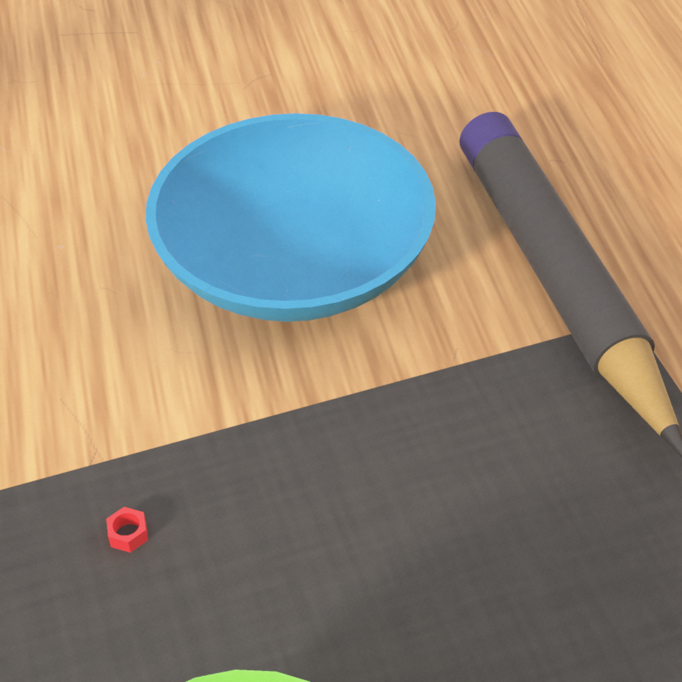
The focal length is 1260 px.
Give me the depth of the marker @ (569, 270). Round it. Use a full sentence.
Seen from the camera, the marker @ (569, 270) lies at a depth of 37cm.
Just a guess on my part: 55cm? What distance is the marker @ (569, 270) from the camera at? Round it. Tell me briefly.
The camera sees the marker @ (569, 270) at a depth of 37cm.
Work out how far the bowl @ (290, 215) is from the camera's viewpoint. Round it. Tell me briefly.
The z-distance from the camera to the bowl @ (290, 215) is 41cm.
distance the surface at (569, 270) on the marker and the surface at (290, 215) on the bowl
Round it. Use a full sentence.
Between the surface at (569, 270) on the marker and the surface at (290, 215) on the bowl, the distance is 9cm.
